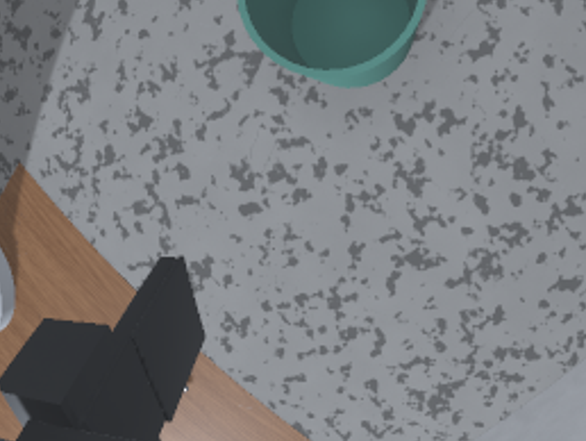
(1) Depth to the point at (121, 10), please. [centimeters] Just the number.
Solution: 29.9
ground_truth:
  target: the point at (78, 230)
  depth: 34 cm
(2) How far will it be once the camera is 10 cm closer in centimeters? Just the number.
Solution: 24
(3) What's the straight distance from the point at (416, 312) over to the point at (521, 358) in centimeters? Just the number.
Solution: 7.6
